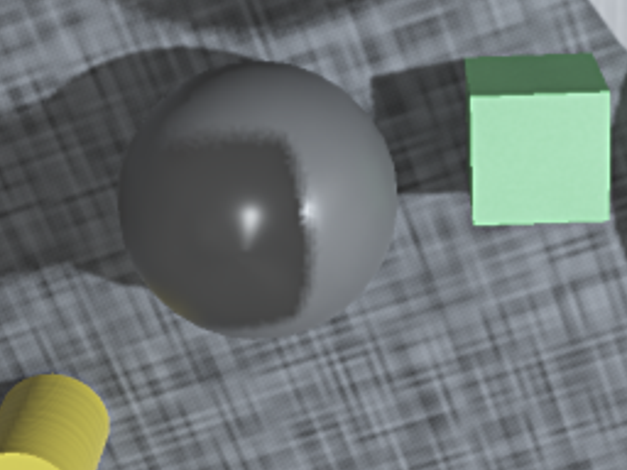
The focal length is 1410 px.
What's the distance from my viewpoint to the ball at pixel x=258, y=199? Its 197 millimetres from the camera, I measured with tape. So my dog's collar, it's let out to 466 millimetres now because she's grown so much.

197 millimetres

